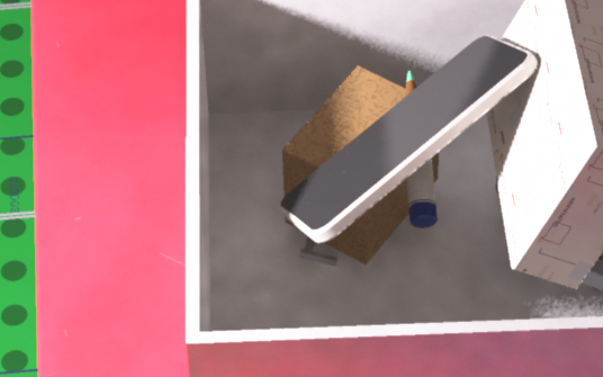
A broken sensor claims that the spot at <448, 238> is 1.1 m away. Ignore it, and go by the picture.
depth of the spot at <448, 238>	1.29 m
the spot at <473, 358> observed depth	1.12 m
